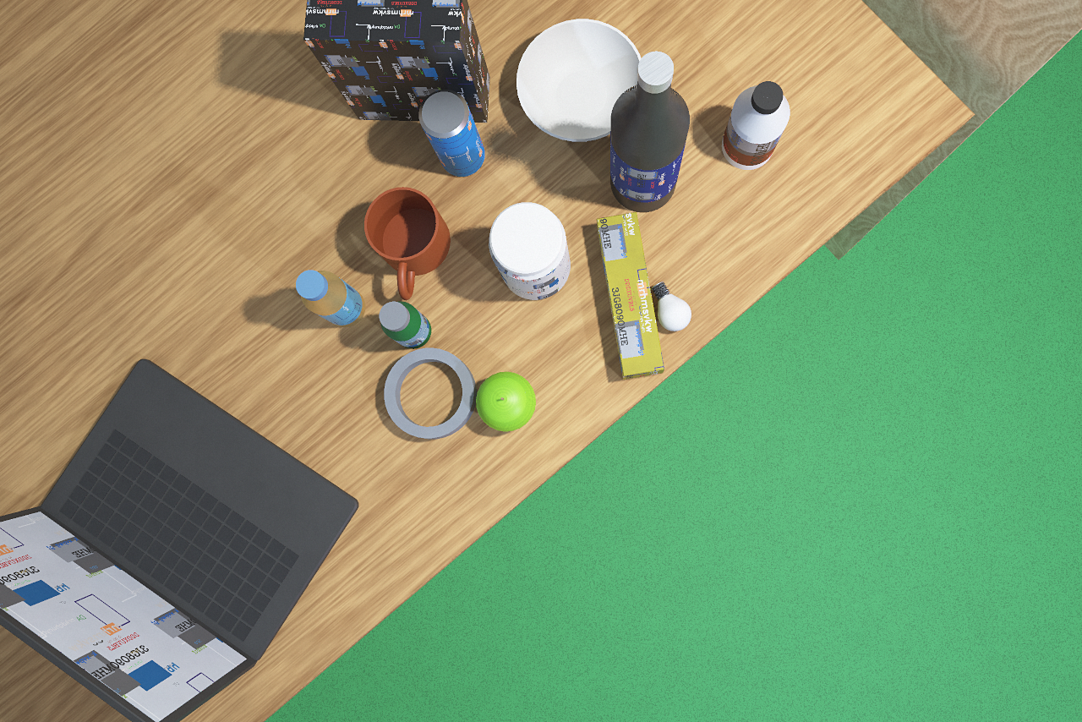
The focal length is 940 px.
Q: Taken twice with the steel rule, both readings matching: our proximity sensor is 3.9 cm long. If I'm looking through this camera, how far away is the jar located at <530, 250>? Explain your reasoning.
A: True span ≈ 7.7 cm
Endpoints: (497, 267), (565, 233)
Span in the image = √((565 − 497)² + (267 − 233)²) = 76 px
Distance from the camera = focal length × true span ÷ span in the image = 940 × 7.7 ÷ 76 = 95.2 cm
